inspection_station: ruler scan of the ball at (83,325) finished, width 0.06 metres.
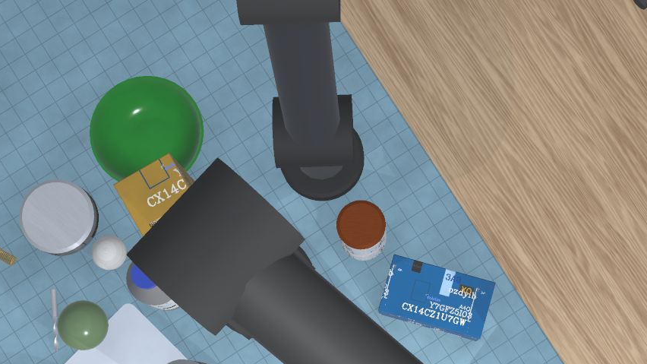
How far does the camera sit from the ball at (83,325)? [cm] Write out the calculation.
Real span = 6.0 cm (your figure)
Opposite edges: (57, 325), (108, 325)
Span in pixels = 108 - 57 = 51 px
Focal length ≈ 1440 px
Depth = focal length * real span / span in pixels = 1440 * 6.0 / 51 = 169.4 cm
